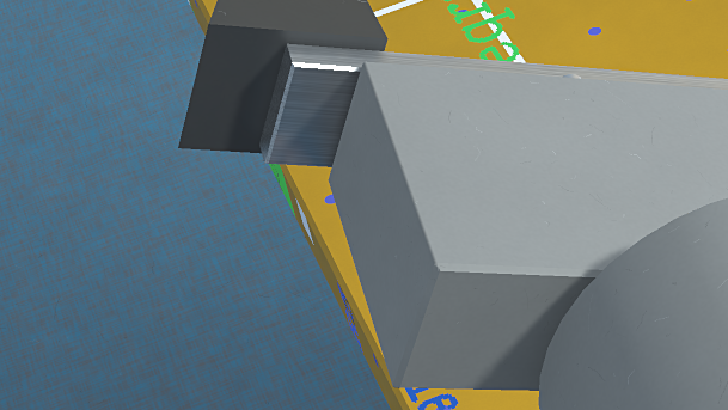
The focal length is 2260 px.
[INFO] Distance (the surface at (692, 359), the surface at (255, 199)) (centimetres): 192
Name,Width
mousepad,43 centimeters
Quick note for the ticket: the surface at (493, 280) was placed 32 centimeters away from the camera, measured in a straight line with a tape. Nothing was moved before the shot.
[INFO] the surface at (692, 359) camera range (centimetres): 30
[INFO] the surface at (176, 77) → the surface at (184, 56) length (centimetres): 3
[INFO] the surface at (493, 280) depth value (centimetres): 32
